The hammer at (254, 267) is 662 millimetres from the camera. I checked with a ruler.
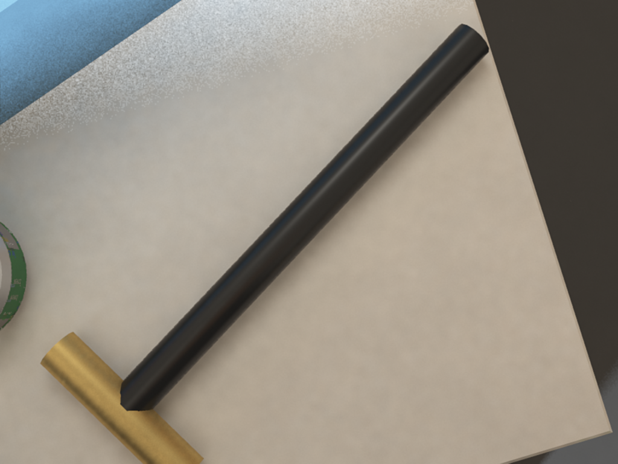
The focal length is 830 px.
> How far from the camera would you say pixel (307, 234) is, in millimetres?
The camera is 668mm from pixel (307, 234).
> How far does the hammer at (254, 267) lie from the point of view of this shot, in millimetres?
No need to estimate: it's 662mm.
